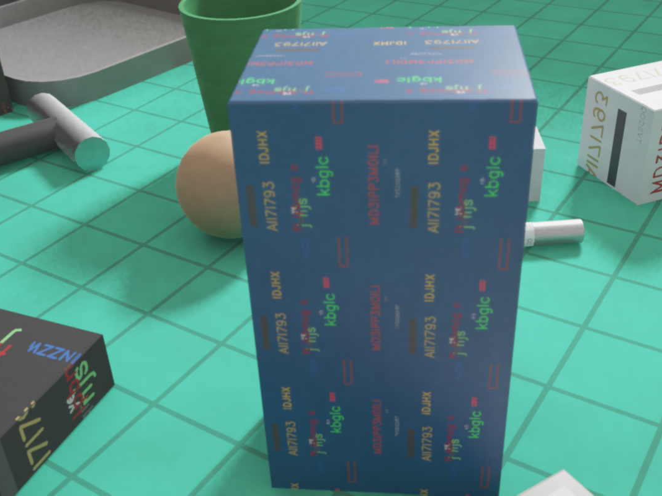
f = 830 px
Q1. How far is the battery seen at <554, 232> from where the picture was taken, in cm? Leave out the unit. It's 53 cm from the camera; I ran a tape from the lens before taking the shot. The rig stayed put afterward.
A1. 53

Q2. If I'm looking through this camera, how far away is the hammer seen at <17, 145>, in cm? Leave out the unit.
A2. 66

